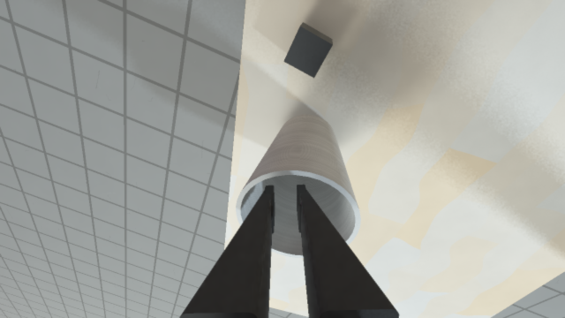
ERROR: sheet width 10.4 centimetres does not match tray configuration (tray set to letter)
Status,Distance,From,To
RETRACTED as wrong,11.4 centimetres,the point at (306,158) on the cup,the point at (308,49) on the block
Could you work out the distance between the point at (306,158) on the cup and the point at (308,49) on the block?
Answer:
~7.5 centimetres
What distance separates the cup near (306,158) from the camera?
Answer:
~13.9 centimetres
